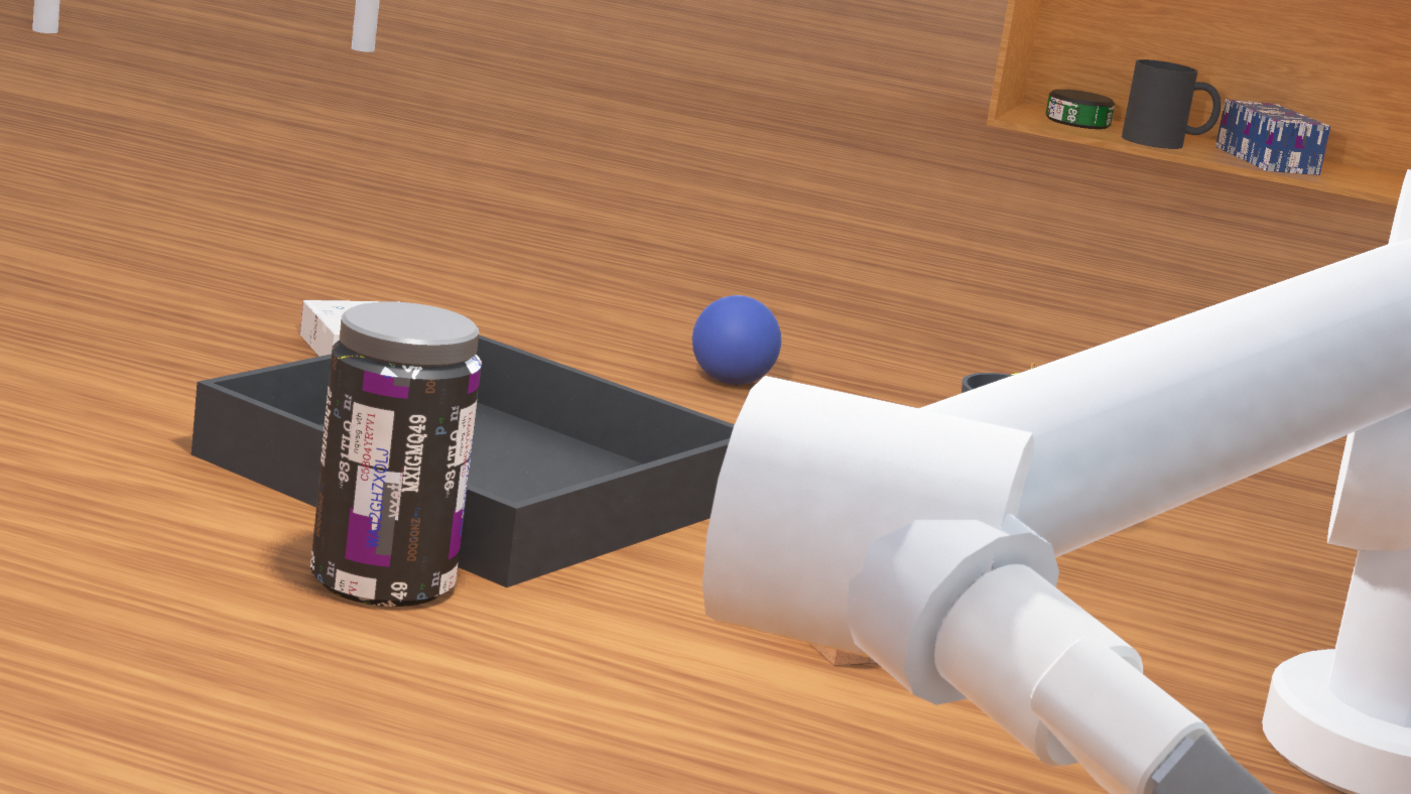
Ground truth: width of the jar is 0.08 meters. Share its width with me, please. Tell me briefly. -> The jar measures 0.08 meters across.
